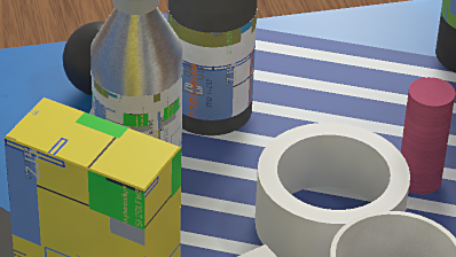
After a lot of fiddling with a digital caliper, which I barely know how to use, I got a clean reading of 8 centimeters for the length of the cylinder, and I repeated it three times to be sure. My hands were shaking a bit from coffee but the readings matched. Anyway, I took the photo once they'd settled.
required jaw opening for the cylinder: 3 centimeters
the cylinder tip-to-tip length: 8 centimeters
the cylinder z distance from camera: 98 centimeters
